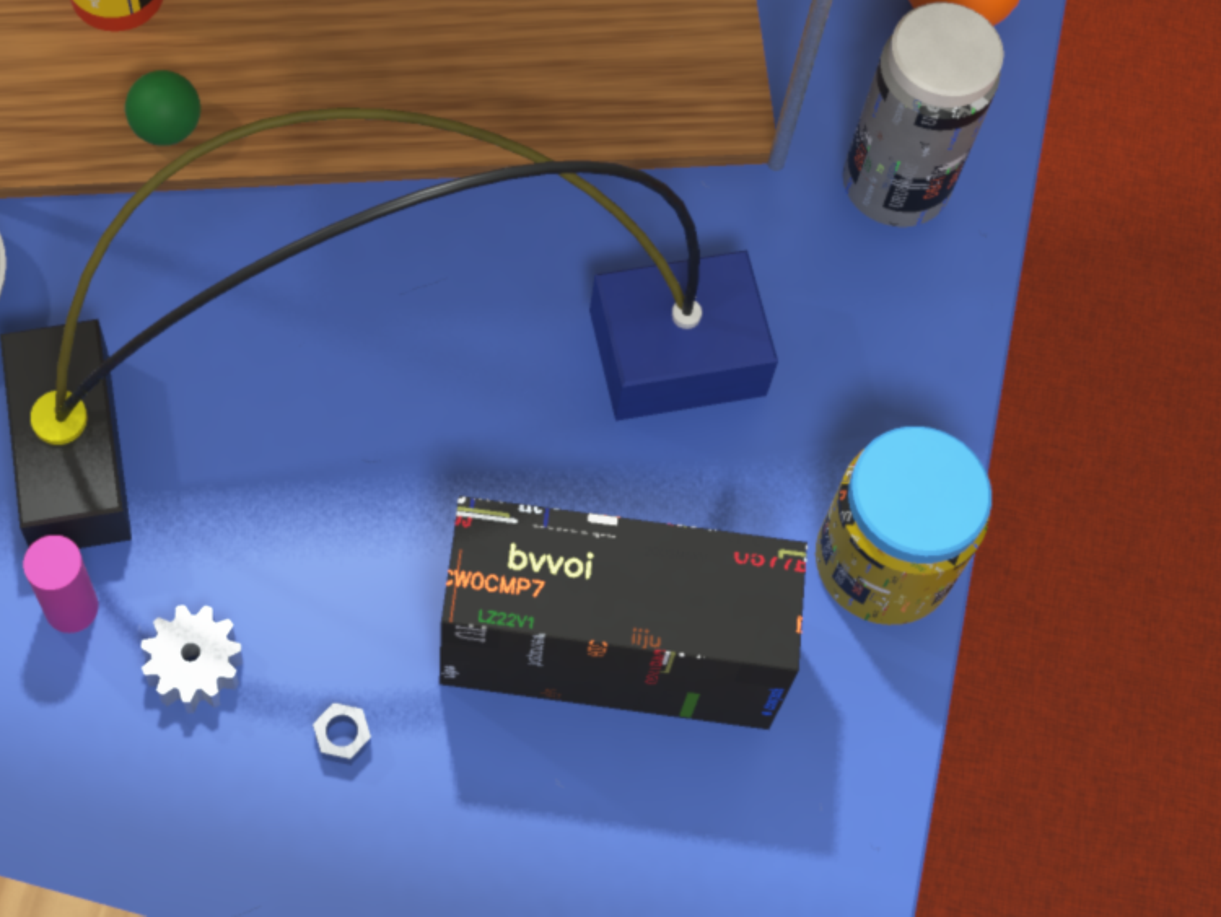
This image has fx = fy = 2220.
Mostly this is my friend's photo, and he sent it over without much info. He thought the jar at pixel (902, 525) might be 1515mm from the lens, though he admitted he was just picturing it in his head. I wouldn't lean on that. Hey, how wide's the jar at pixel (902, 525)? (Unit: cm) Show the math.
Distance ≈ 108.9 cm
Edge pixels: (837, 492), (970, 559)
Size in the image = sqrt((970 - 837)^2 + (559 - 492)^2) = 149 px
True size = distance * size in the image / focal length = 108.9 * 149 / 2220 = 7.3 cm
